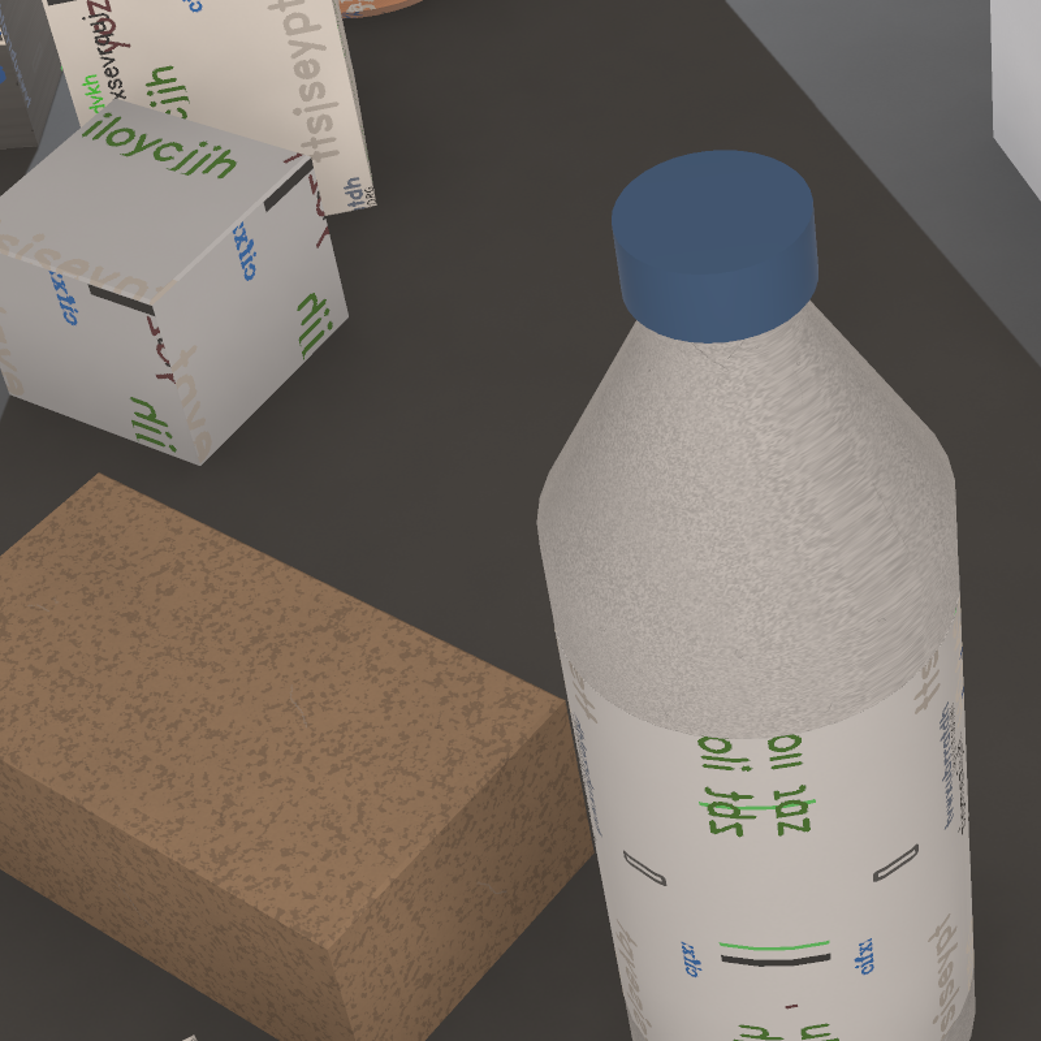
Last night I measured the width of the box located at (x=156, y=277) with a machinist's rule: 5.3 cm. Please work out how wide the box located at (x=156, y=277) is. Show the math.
Actual size = 5.3 cm (from the question)
There's nothing to calculate: the width is 5.3 cm.
